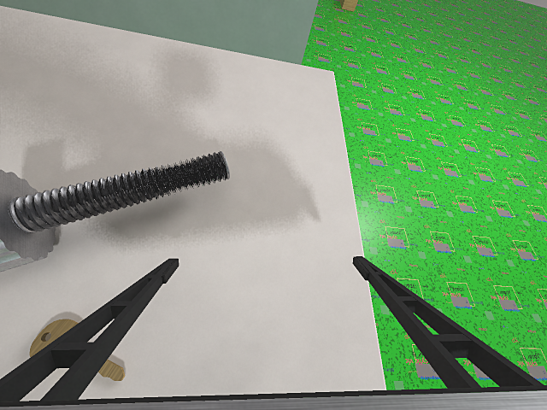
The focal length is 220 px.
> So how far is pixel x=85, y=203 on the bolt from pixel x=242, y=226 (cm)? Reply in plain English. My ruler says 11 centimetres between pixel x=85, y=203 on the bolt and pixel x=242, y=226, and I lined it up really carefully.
It's 11 centimetres, as stated.
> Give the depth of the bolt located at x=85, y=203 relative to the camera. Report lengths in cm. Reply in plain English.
The camera is 14.7 centimetres from the bolt located at x=85, y=203.
